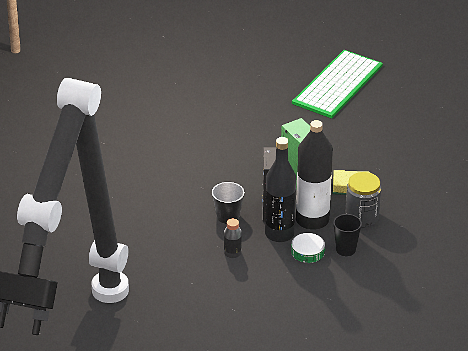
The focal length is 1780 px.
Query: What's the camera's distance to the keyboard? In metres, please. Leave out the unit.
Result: 5.1
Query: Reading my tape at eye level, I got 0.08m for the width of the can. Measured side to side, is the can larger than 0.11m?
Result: No.
